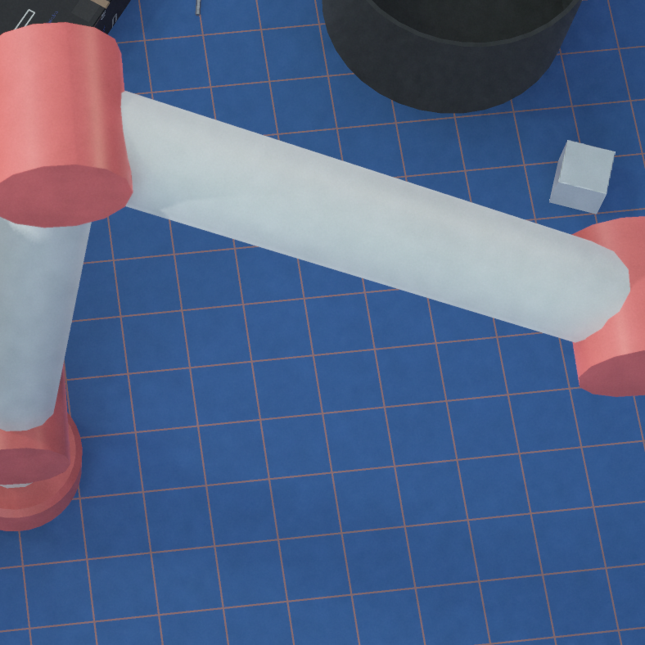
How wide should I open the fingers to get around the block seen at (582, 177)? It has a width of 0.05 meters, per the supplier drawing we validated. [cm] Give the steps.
Physical span = 5.0 cm (as stated)
There's nothing to calculate: the width is 5.0 cm.
